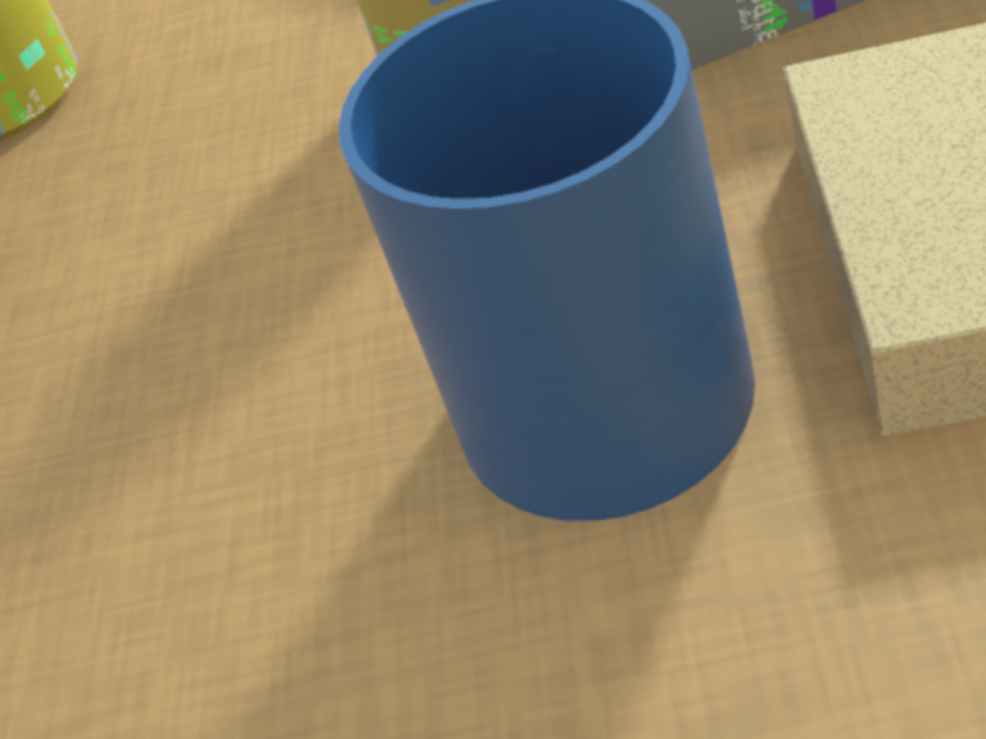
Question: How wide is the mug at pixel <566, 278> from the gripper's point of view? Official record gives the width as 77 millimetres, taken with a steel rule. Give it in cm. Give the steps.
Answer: Real size = 7.7 cm (your figure)
No estimate is needed, so the answer is 7.7 cm.
